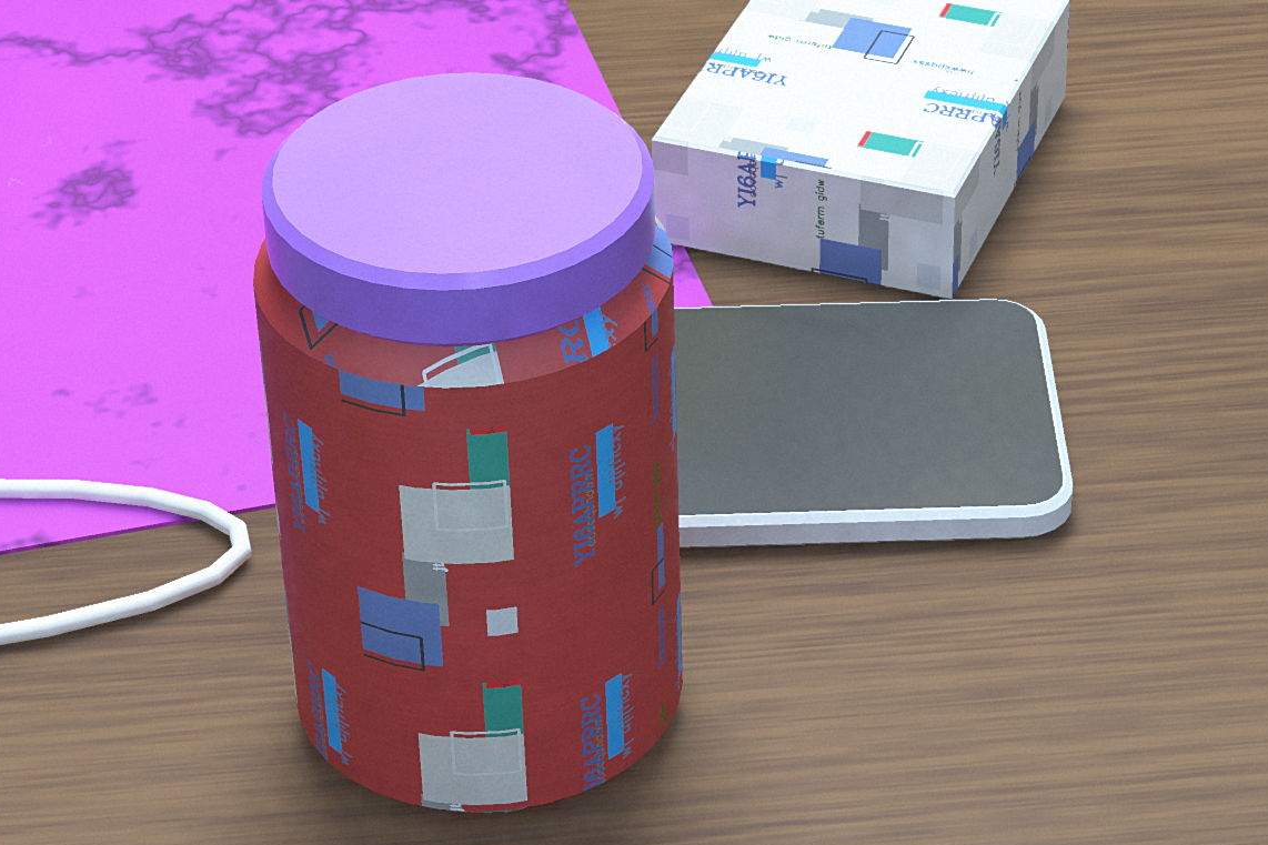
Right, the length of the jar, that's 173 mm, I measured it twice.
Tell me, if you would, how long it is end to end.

173 mm.

